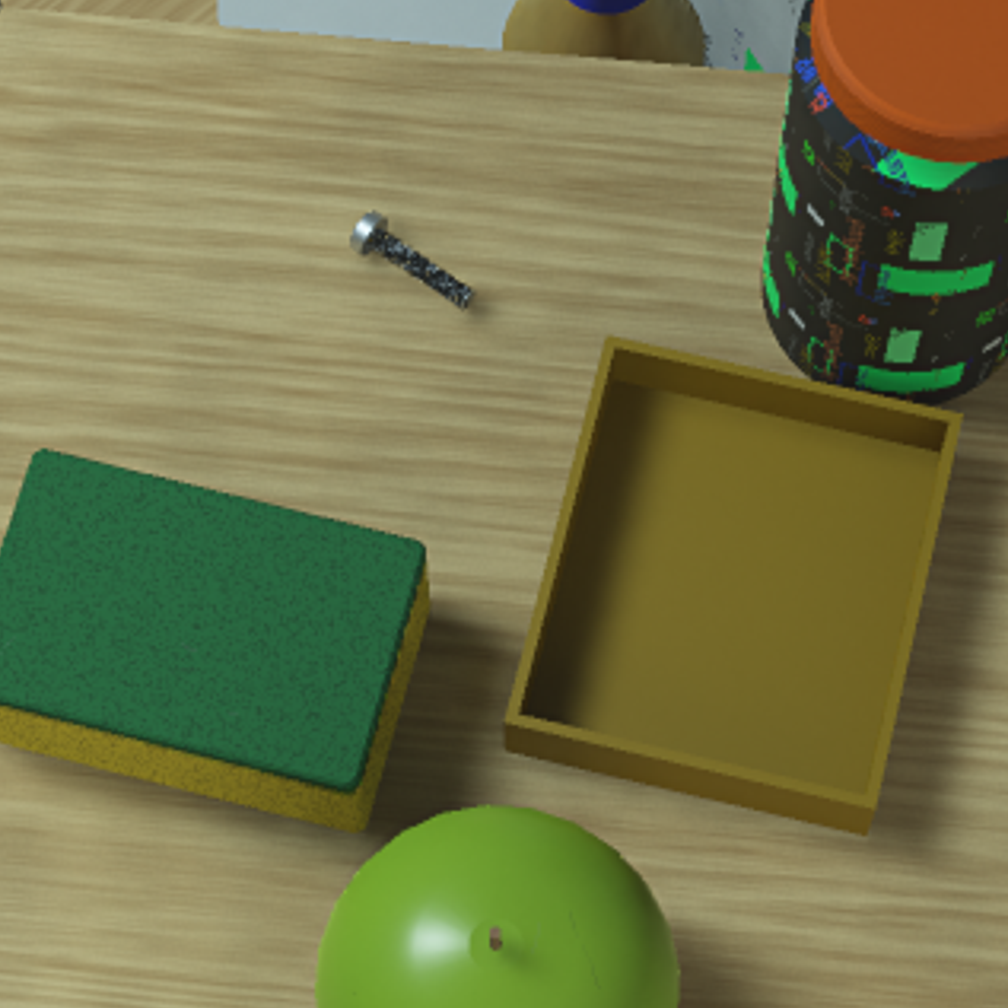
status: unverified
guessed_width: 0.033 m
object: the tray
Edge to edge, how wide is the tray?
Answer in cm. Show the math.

Depth ≈ 79.6 cm
Edges: (550, 541), (912, 624)
Span in the image = √((912 − 550)² + (624 − 541)²) = 371 px
Focal length ≈ 3330 px
Actual span = depth × span in the image / focal length = 79.6 × 371 / 3330 = 8.9 cm
